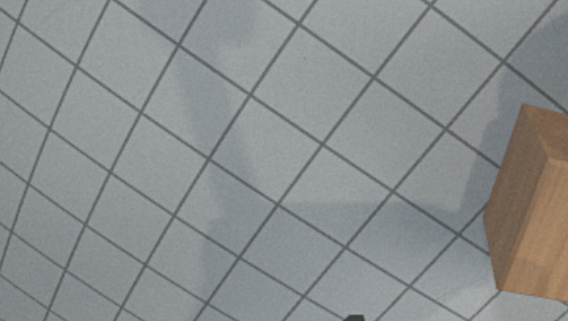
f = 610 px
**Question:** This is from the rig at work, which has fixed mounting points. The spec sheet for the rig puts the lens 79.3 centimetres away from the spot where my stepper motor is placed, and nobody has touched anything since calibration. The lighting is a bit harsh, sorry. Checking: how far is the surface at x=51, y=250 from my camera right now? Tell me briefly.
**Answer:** The surface at x=51, y=250 is at a depth of 27 centimetres.

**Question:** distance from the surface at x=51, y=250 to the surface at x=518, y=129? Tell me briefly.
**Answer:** Between the surface at x=51, y=250 and the surface at x=518, y=129, the distance is 21 centimetres.

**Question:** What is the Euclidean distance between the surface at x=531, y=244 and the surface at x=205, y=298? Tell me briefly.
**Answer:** The 3D distance between the surface at x=531, y=244 and the surface at x=205, y=298 comes to 14.8 centimetres.

